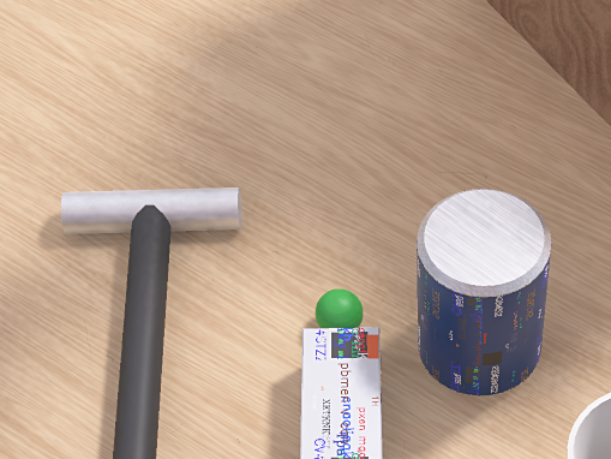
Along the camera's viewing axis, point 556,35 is 1137 mm out.
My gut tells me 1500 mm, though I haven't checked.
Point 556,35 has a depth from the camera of 1137 mm.
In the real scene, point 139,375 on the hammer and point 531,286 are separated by 236 mm, point to point.
